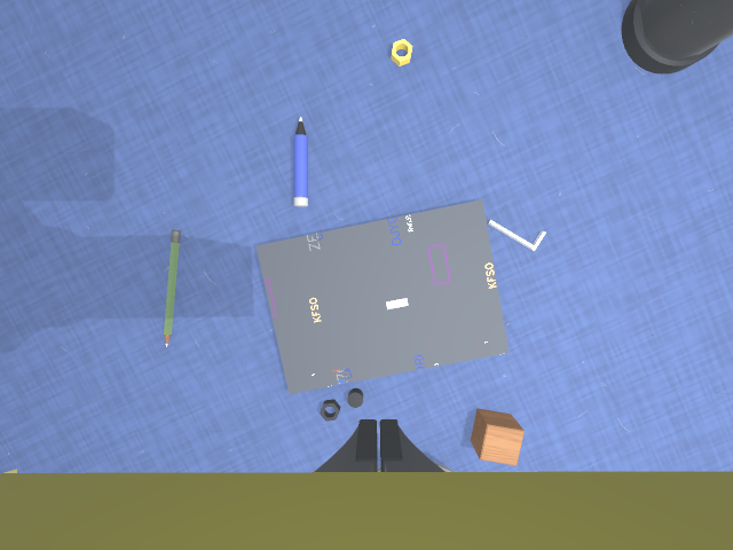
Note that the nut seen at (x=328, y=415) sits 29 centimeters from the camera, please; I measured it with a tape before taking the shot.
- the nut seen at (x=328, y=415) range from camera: 29 centimeters
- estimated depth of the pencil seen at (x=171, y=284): 28 centimeters
